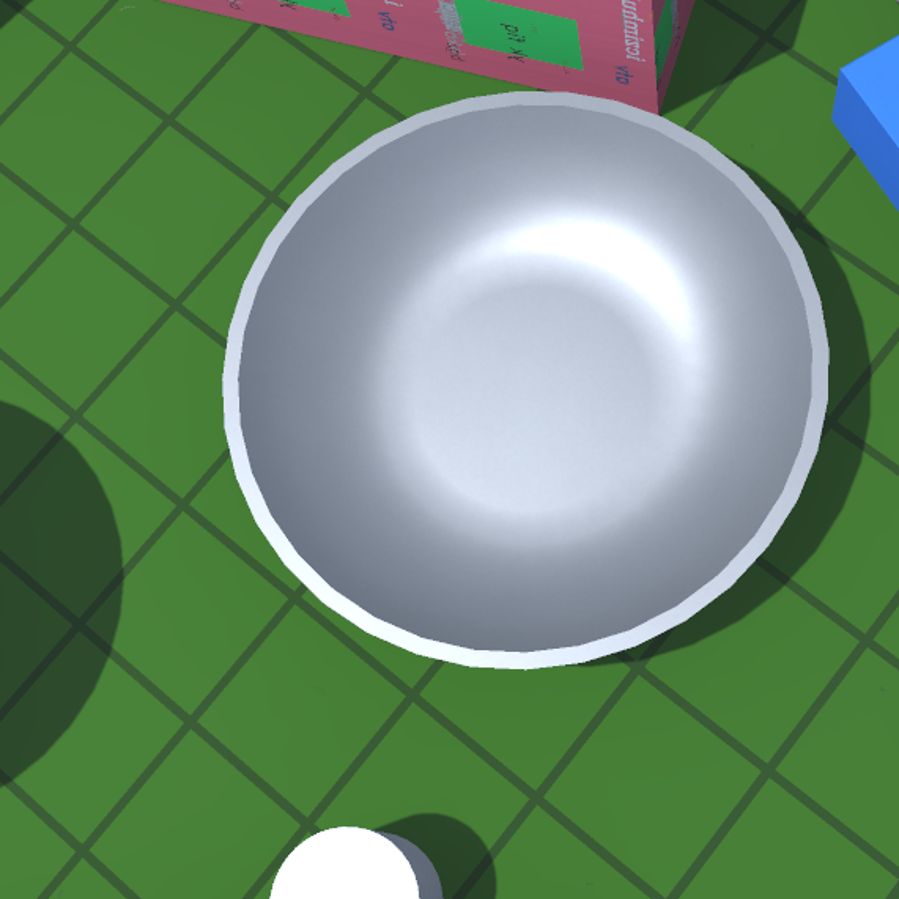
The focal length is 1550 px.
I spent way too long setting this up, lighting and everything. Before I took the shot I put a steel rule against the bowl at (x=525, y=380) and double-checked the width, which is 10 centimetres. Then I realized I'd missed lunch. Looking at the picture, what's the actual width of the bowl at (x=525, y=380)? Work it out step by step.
True span = 10.0 cm (your figure)
Answer: 10.0 cm
